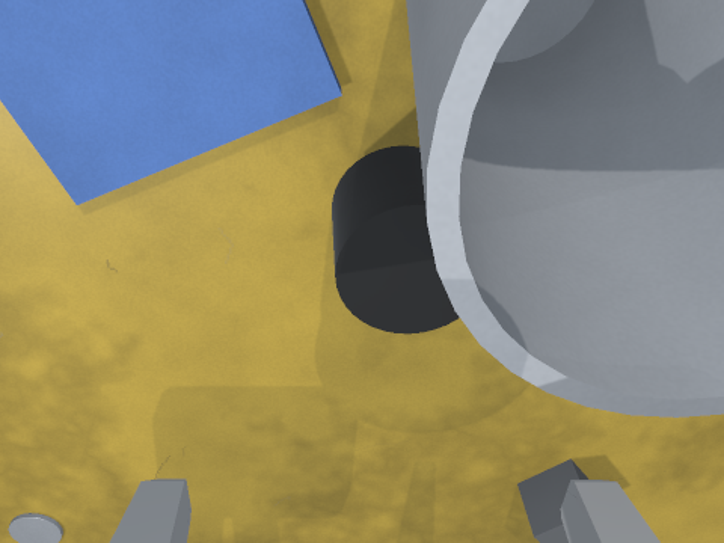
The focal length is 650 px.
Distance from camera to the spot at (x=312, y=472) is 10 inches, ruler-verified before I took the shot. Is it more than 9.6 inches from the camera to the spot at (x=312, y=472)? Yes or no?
yes
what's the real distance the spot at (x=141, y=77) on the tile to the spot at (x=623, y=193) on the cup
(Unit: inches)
4.4 inches
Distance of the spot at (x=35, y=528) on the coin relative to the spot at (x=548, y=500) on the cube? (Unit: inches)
8.1 inches
